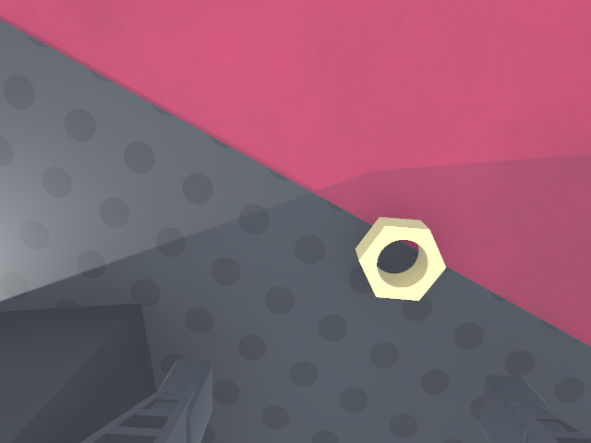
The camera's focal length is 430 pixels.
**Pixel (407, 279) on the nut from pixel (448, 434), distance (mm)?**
It's about 56 millimeters.

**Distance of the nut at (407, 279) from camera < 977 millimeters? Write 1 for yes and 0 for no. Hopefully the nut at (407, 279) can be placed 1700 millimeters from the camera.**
1

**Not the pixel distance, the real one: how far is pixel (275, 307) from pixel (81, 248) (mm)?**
Approximately 58 millimeters.

